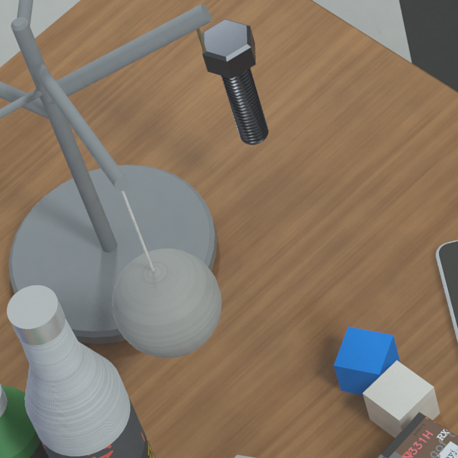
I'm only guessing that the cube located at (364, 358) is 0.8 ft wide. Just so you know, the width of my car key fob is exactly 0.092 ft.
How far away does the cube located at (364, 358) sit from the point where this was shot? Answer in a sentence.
The distance between the lens and the cube located at (364, 358) is 4.7 ft.
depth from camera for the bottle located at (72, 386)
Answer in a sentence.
The camera is separated from the bottle located at (72, 386) by 4.3 ft.
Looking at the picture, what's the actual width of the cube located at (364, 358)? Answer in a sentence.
The cube located at (364, 358) measures 0.1 ft across.
